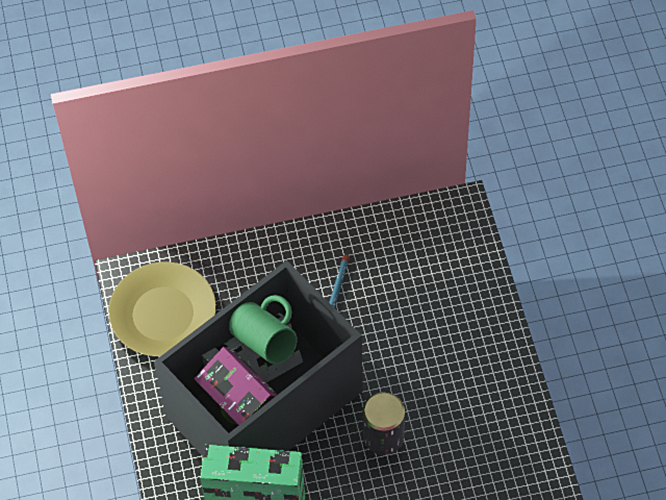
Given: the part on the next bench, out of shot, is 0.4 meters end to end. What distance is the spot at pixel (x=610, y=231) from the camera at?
4.57 meters
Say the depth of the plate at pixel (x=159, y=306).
3.7 meters
